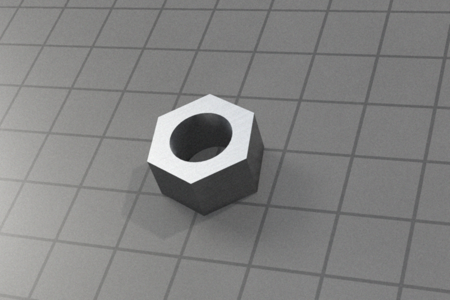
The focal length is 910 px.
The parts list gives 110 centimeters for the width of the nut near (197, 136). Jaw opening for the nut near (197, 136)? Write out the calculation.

110 centimeters can't be right, so I'll go by the picture.
Depth ≈ 34.8 cm
Edges: (155, 178), (259, 131)
Span in pixels = √((259 - 155)² + (178 - 131)²) = 114 px
Actual span = depth × span in pixels / focal length = 34.8 × 114 / 910 = 4.4 cm
